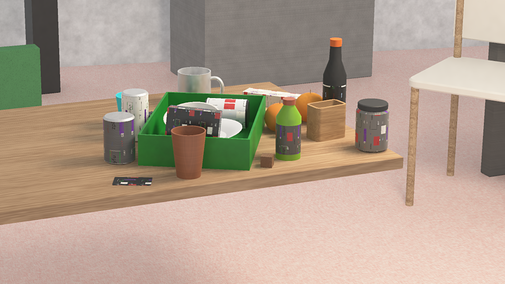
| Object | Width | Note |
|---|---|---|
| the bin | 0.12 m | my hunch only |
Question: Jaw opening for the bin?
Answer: 0.1 m

